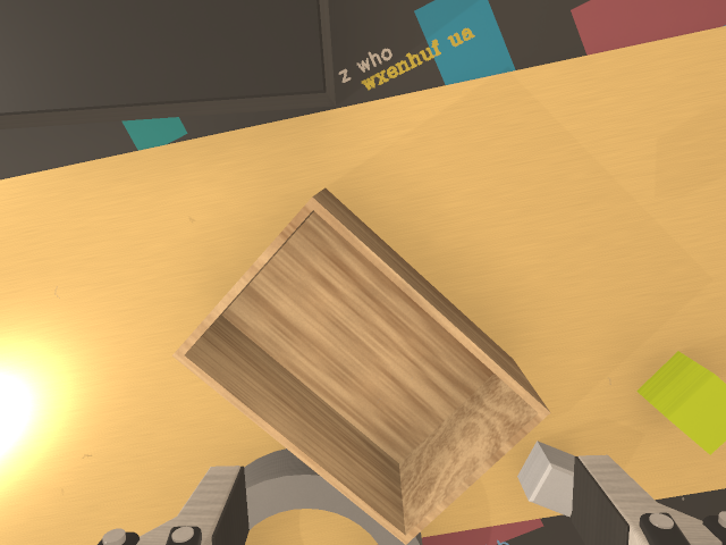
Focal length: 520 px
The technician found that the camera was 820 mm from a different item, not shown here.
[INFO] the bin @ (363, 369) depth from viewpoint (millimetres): 246
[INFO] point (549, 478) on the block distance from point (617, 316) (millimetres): 81
